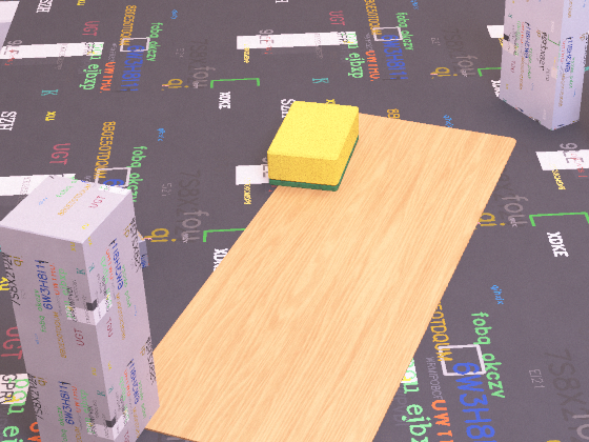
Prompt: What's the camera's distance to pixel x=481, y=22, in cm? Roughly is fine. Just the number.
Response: 151

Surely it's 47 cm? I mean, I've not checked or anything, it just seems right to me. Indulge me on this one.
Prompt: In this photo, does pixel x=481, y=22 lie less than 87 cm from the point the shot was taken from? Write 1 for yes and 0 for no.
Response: 0

